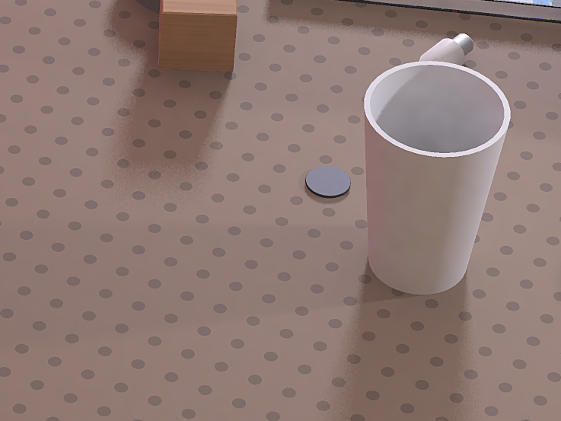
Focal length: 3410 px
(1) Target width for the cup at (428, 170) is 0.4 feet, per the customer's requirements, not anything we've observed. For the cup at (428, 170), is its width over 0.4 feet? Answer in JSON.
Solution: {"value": false}
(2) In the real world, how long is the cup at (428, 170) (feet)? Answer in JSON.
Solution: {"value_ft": 0.4}
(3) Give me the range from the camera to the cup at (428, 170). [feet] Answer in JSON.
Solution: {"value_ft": 5.6}
